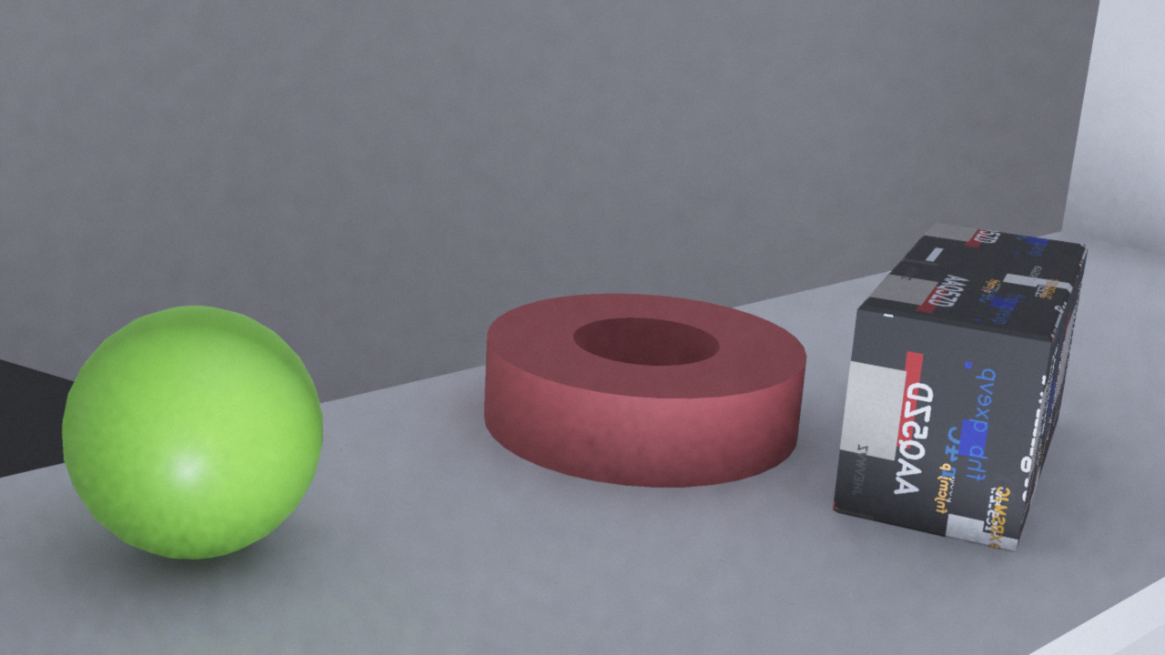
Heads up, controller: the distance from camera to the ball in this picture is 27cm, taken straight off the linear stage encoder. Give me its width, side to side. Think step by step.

Distance = 27.0 cm (as stated)
Edge pixels: (66, 401), (317, 464)
Apparent size = √((317 − 66)² + (464 − 401)²) = 259 px
Focal length ≈ 1420 px
Actual size = distance × apparent size ÷ focal length = 27.0 × 259 ÷ 1420 = 4.9 cm
